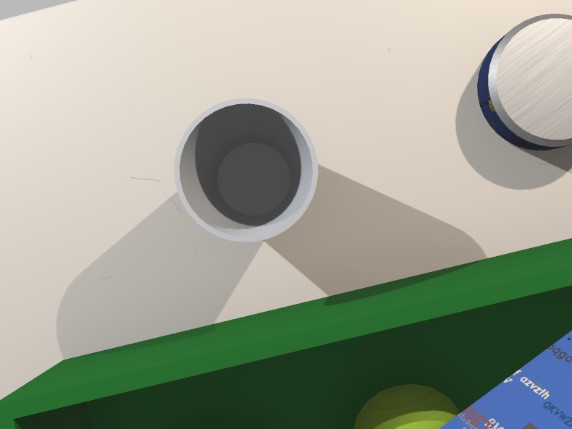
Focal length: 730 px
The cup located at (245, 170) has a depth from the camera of 49.1 centimeters.
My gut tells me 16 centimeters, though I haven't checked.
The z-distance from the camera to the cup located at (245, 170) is 49.1 centimeters.
